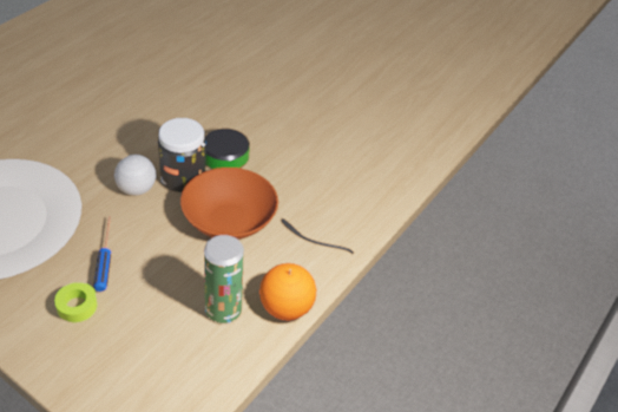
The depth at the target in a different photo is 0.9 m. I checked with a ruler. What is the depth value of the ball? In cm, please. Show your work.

Actual size ≈ 6.5 cm
Edges: (120, 161), (149, 189)
Size in the image = √((149 - 120)² + (189 - 161)²) = 40 px
Focal length ≈ 750 px
Distance from the camera = focal length · actual size / size in the image = 750 · 6.5 / 40 = 121.9 cm
